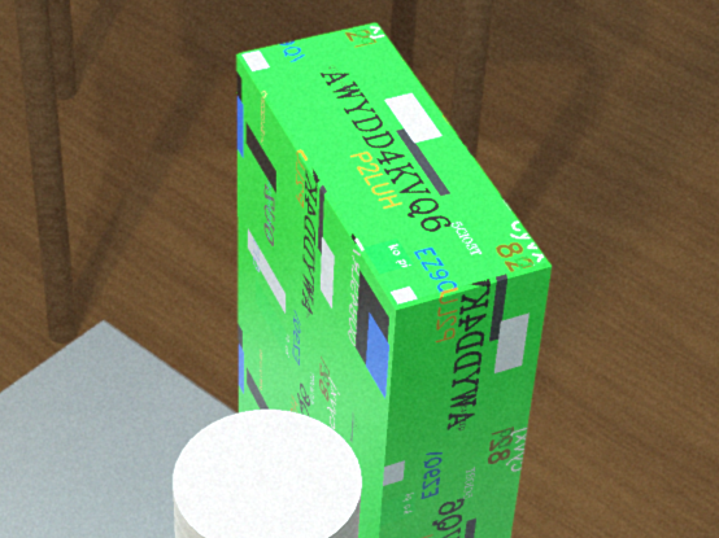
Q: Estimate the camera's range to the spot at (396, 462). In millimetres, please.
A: 432
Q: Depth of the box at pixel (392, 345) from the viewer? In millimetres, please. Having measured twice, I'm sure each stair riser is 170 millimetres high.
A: 405
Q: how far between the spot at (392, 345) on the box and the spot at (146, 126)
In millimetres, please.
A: 1735
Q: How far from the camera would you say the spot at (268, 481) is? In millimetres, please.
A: 304
